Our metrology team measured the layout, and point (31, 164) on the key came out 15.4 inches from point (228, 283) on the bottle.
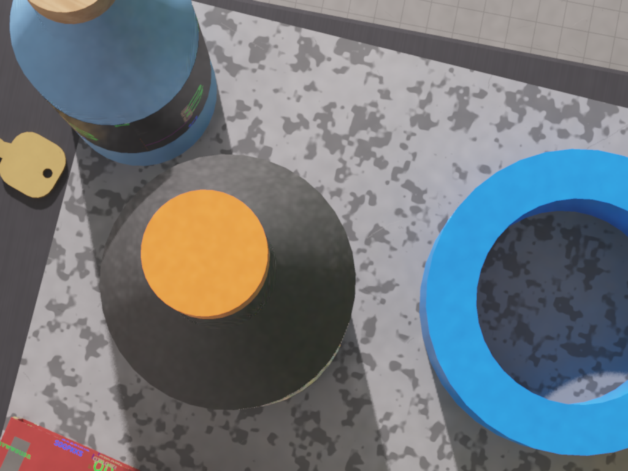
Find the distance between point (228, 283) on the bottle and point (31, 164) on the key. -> 15.4 inches
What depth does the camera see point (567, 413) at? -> 33.9 inches
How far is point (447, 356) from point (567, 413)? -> 2.3 inches
